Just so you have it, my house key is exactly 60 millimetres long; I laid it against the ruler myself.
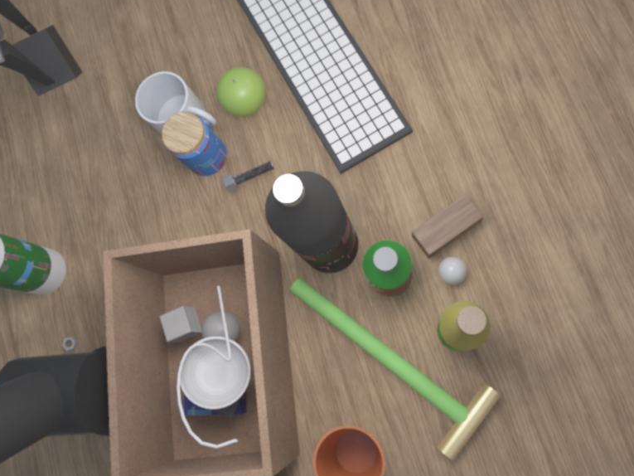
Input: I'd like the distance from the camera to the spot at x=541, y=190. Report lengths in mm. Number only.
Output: 882
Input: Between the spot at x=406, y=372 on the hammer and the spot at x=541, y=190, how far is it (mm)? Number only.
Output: 336
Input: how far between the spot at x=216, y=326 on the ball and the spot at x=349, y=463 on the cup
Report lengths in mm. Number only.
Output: 272
